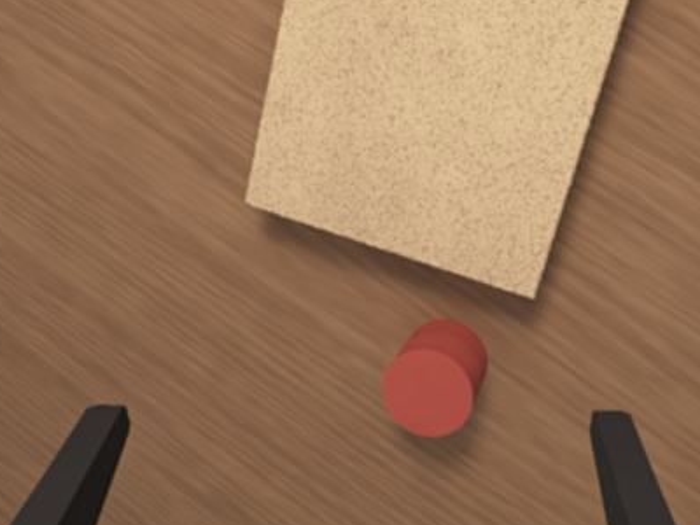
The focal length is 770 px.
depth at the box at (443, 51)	29 centimetres
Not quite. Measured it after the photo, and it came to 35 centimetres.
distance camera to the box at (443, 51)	35 centimetres
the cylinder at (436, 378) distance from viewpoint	38.2 centimetres
